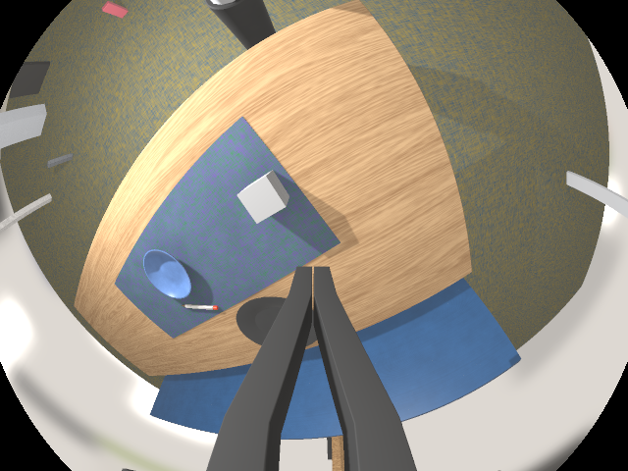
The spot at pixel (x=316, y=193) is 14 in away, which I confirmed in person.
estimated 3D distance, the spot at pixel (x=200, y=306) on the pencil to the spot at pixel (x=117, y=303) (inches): 18
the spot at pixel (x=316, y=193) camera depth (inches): 14
